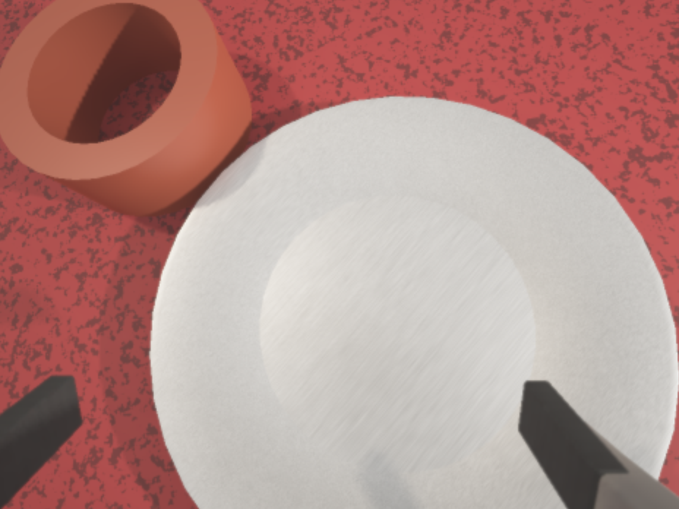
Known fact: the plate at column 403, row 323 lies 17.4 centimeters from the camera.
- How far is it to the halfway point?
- 8.7 centimeters
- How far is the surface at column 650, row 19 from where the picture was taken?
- Around 20.1 centimeters
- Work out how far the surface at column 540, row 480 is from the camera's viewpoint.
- Around 14.9 centimeters
